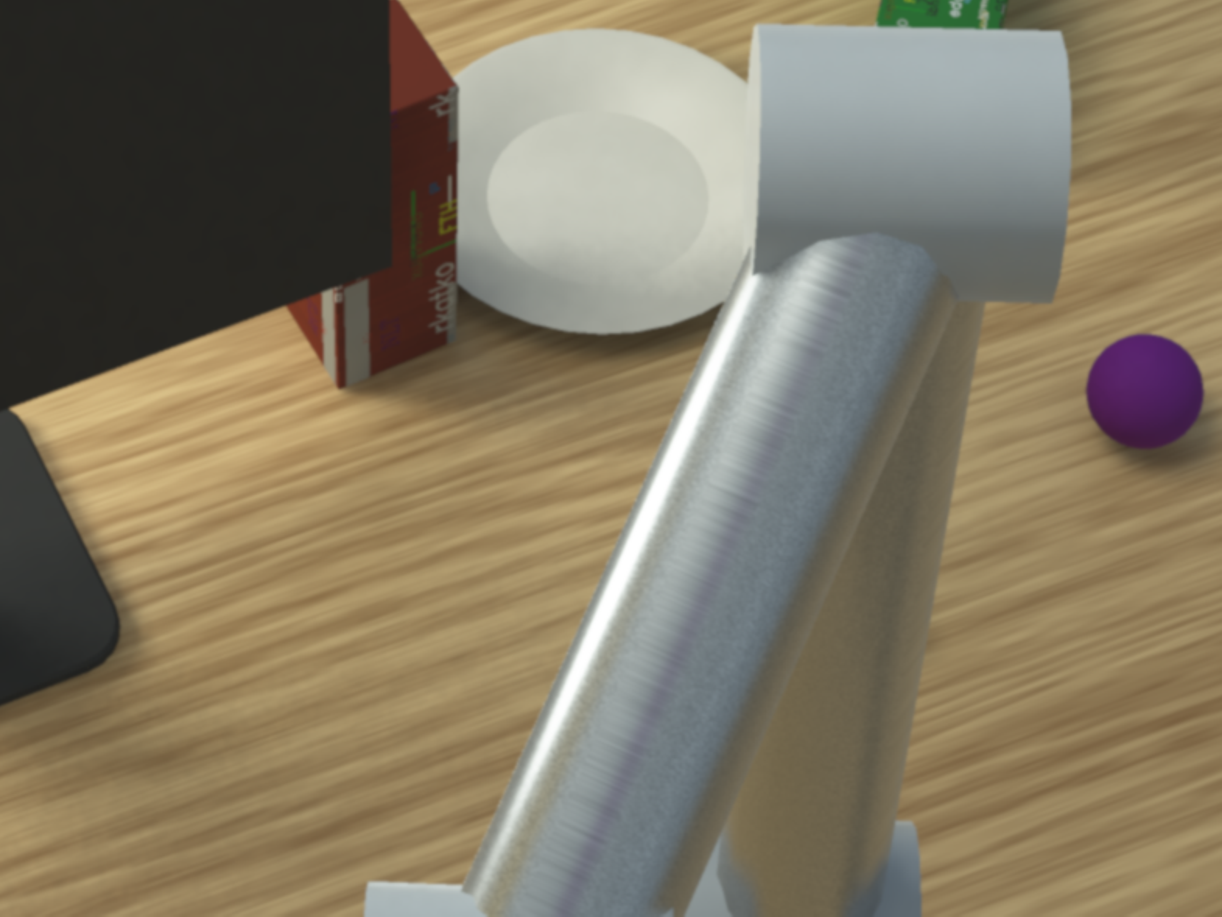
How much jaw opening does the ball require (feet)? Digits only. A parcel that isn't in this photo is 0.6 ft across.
0.2
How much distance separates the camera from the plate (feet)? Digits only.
7.1
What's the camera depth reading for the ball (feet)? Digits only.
6.6
